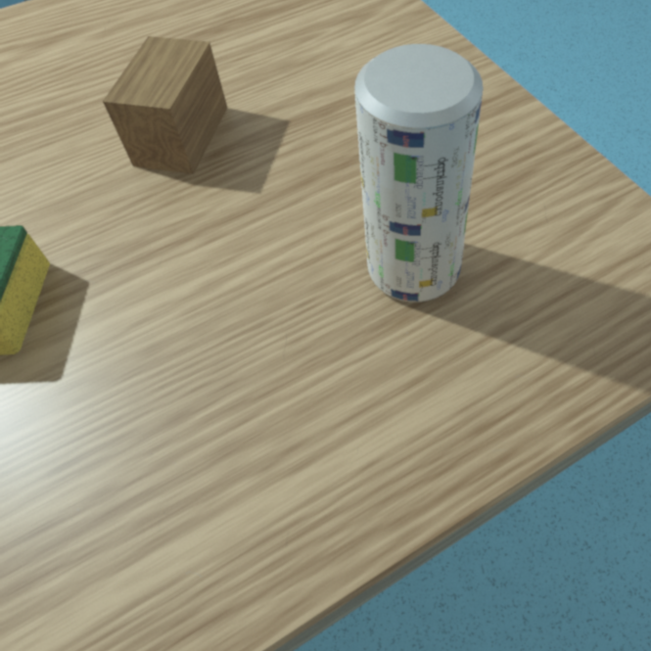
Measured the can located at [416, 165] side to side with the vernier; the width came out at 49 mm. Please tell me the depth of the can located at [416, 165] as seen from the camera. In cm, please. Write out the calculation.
Real size ~ 4.9 cm (your figure)
Edge pixels: (361, 173), (472, 173)
Size in pixels = 472 - 361 = 111 px
Focal length ~ 640 px
Distance from the camera = focal length * real size / size in pixels = 640 * 4.9 / 111 = 28.3 cm
